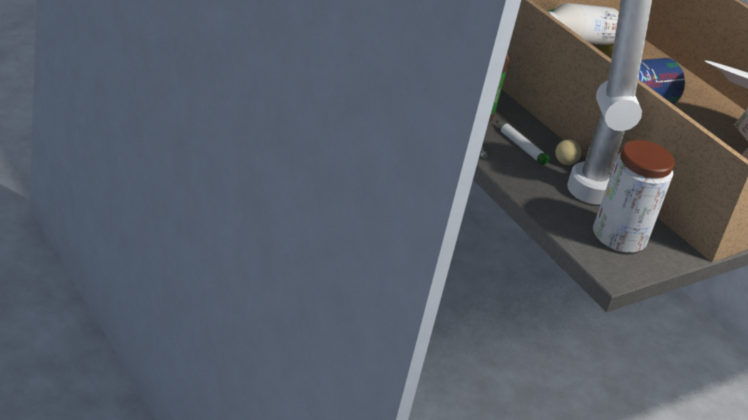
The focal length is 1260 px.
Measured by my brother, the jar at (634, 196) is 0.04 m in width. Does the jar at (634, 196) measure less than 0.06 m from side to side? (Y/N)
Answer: Y
